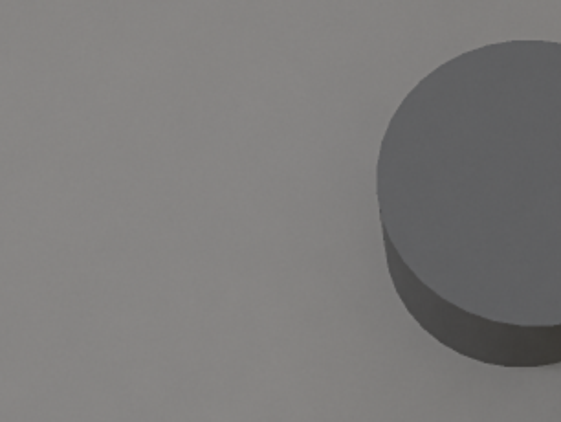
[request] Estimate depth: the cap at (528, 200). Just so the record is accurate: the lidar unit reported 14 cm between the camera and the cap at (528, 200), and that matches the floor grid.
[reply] 14 cm
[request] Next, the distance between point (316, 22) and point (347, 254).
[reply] 4.5 cm
